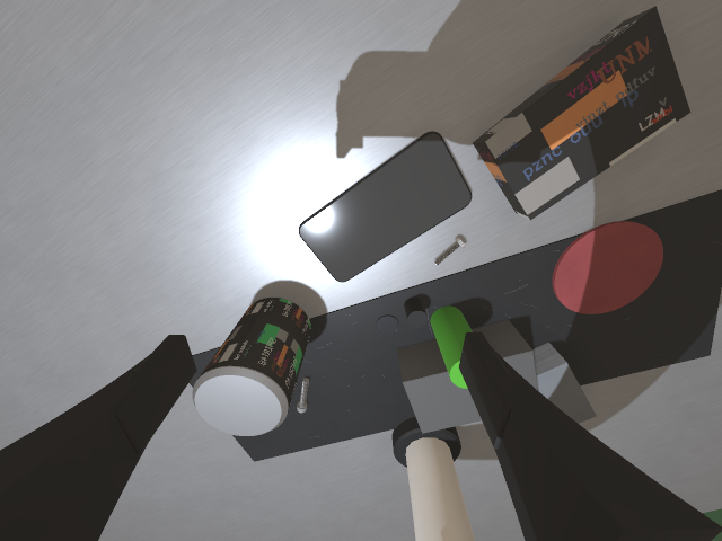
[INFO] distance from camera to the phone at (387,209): 0.26 m
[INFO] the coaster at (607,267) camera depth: 0.28 m
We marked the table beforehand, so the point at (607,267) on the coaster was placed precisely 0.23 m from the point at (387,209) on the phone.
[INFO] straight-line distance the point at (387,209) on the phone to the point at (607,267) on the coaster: 0.23 m
